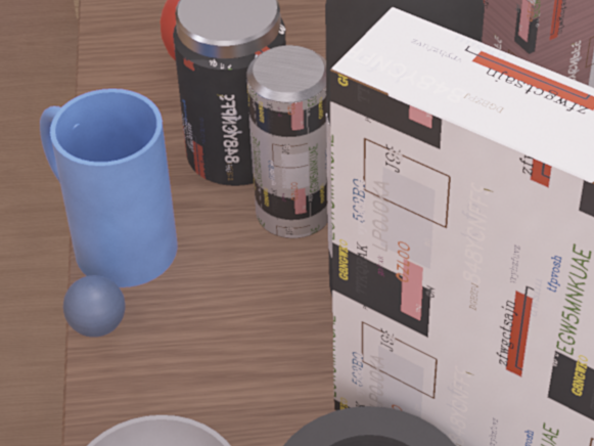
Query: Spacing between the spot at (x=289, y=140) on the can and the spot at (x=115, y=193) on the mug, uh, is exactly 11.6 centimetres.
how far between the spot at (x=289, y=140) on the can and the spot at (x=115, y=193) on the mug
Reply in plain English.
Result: It's 11.6 centimetres, as stated.
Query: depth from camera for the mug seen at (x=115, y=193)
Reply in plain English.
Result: It's 92.3 centimetres away.
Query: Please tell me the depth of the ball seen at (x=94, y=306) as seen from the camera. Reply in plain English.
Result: The camera is 93.2 centimetres from the ball seen at (x=94, y=306).
